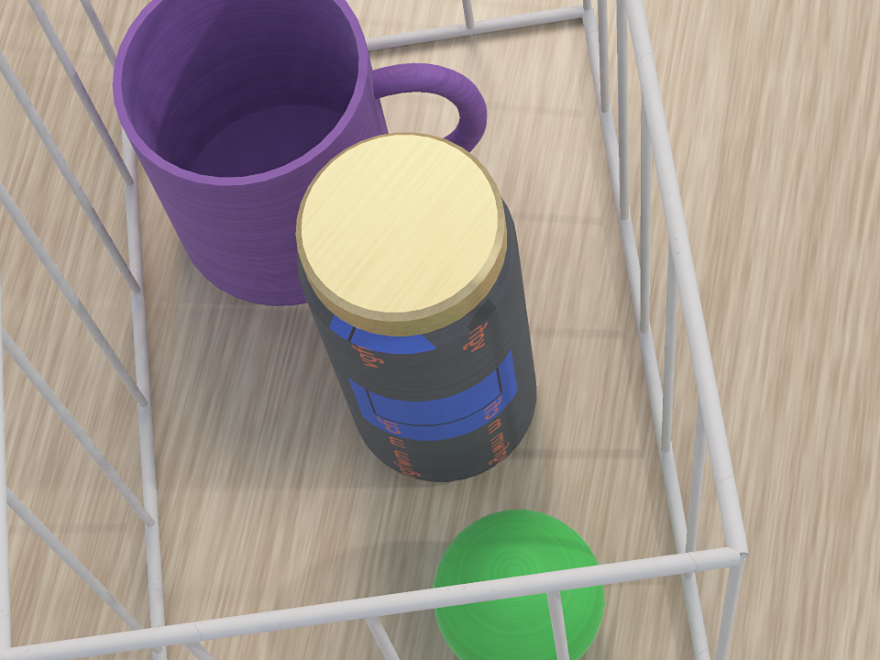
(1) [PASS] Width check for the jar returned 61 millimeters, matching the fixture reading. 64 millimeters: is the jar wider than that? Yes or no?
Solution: no
